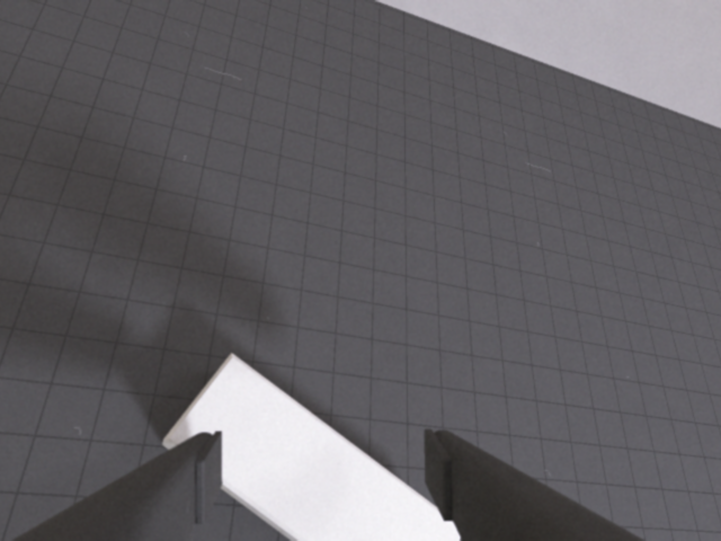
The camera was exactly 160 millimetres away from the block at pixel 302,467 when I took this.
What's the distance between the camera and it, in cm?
16 cm.
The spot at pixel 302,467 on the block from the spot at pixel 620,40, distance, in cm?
250.6 cm.
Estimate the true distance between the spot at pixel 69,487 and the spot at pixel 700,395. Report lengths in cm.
34.3 cm.
